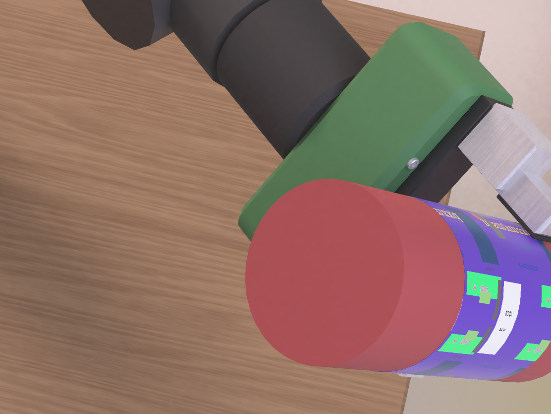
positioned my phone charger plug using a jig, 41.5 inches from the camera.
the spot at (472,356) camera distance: 24.3 inches
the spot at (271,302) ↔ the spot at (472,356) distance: 3.1 inches
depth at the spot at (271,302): 23 inches
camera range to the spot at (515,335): 24.8 inches
